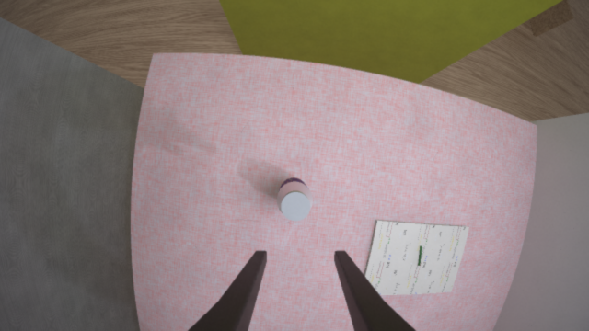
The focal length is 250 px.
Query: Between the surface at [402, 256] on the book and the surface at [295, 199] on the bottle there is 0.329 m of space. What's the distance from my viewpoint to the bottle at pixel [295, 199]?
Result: ~0.331 m
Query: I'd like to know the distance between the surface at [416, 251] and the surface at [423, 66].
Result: ~1.085 m
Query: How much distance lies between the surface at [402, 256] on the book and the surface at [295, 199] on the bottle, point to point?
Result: 0.329 m
